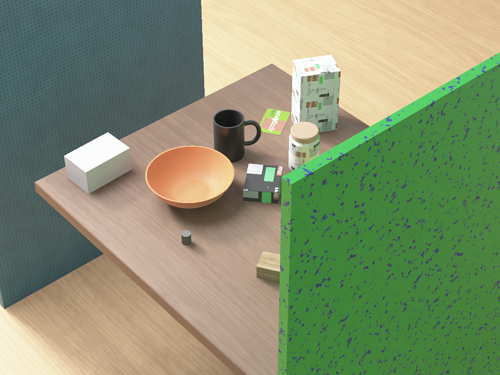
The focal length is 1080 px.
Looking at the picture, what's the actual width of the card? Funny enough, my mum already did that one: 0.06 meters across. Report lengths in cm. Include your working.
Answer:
Actual span ≈ 6.0 cm (as stated)
No estimate is needed, so the answer is 6.0 cm.
